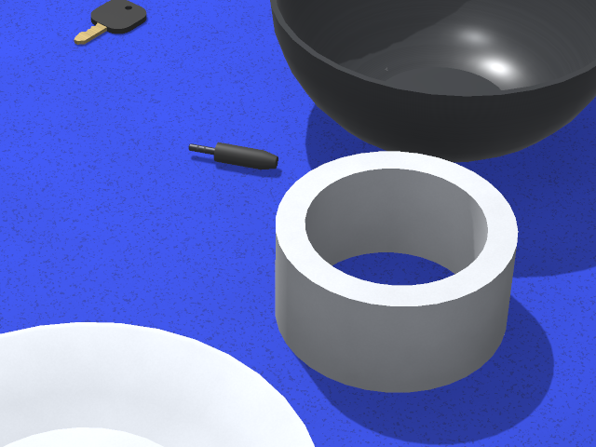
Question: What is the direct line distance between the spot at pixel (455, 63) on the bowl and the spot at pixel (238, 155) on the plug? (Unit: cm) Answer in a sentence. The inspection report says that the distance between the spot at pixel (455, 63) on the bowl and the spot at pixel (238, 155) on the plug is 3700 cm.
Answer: I think there's been a mix-up: it looks like 13.9 cm, not 3700 cm.

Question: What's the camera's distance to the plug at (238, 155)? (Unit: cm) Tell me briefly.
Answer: Around 77.1 cm.

